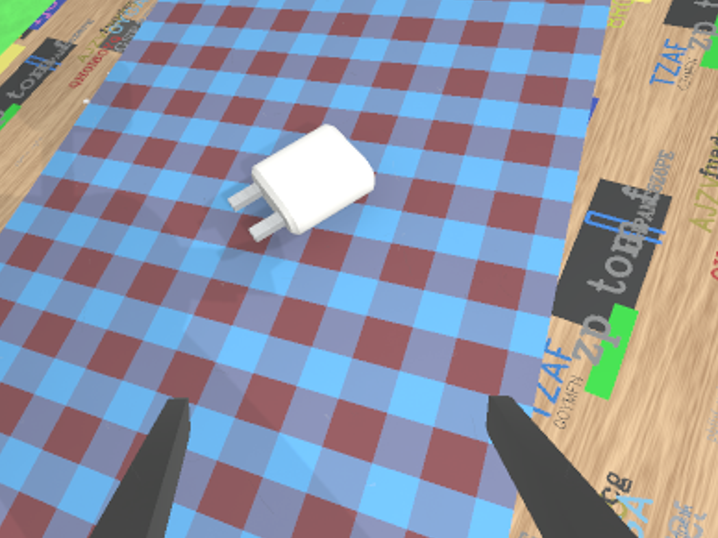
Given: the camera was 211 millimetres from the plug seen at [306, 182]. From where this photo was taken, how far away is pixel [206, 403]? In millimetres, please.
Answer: 190 millimetres
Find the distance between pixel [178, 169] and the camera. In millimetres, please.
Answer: 242 millimetres
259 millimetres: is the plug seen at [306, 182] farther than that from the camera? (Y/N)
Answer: N
